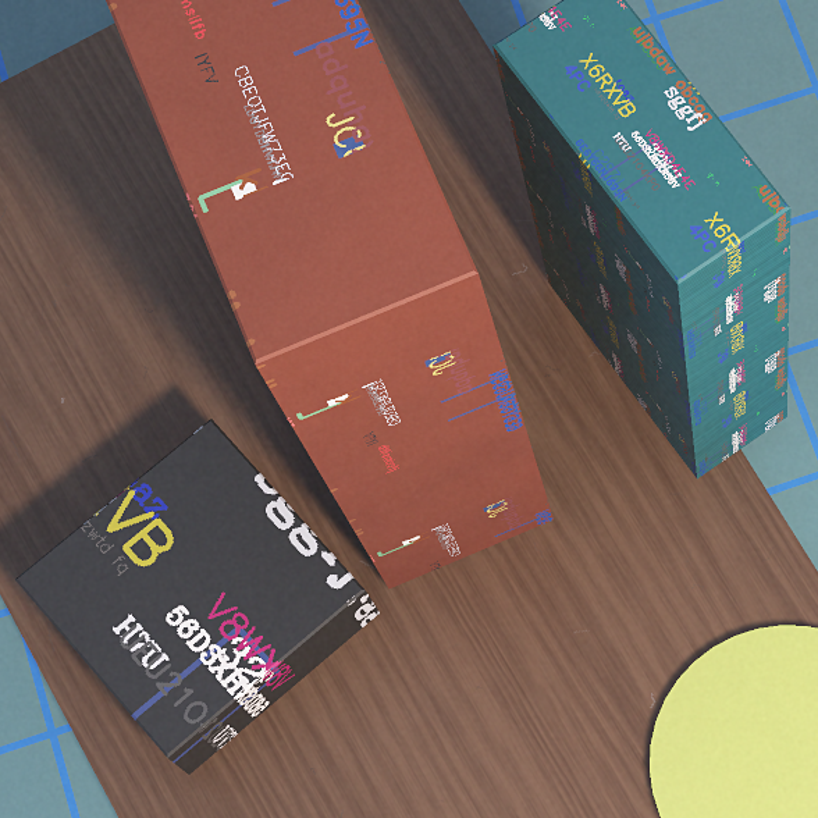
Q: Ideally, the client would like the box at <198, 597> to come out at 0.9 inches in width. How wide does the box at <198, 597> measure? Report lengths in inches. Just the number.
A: 3.1
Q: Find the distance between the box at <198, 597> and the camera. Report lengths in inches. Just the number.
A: 29.2
